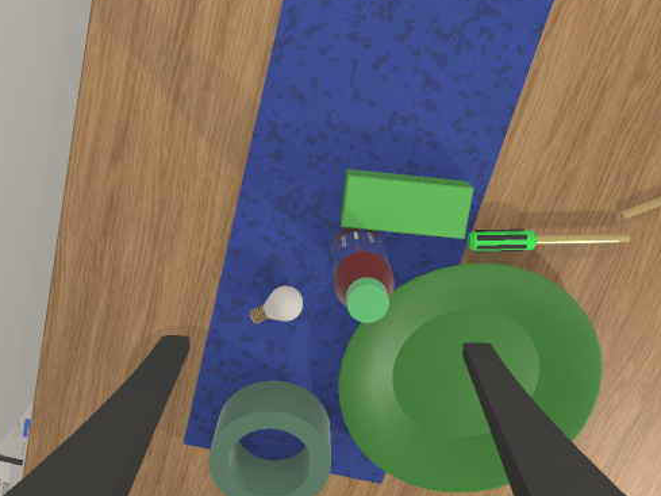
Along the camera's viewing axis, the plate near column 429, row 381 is 55.3 cm out.
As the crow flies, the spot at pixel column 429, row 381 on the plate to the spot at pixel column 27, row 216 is 81.9 cm.
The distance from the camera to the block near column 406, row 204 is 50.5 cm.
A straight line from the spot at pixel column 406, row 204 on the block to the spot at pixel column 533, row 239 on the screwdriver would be 12.9 cm long.
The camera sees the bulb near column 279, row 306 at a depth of 53.2 cm.
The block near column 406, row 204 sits 50.5 cm from the camera.
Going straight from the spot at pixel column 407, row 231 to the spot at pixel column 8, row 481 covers 195.8 cm.
